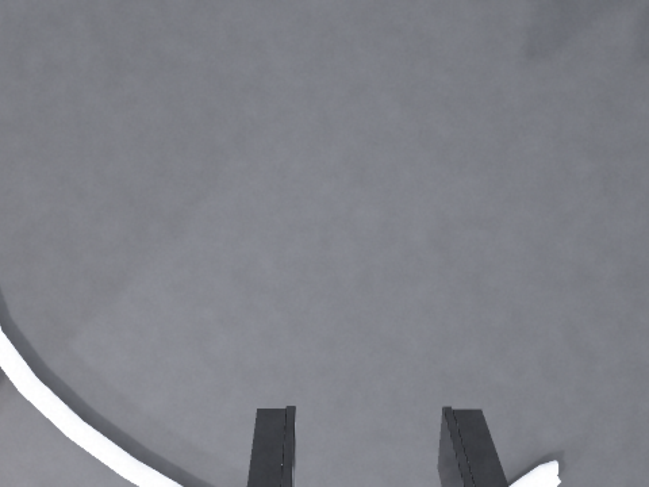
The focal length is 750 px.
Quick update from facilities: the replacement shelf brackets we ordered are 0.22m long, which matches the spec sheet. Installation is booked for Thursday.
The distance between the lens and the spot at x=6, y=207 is 0.253m.
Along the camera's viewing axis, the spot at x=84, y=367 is 0.257m out.
